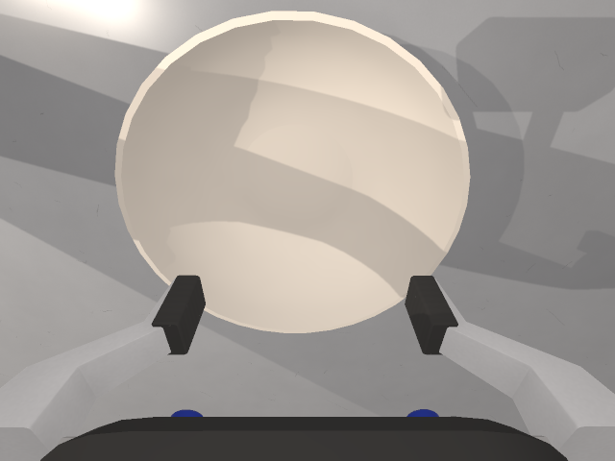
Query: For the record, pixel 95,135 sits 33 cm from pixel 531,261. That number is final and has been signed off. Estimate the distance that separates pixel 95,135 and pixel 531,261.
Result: I'll go with the given 33 cm.
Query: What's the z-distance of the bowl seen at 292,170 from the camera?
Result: That's 21 cm.
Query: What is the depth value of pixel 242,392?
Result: 34 cm from the camera.
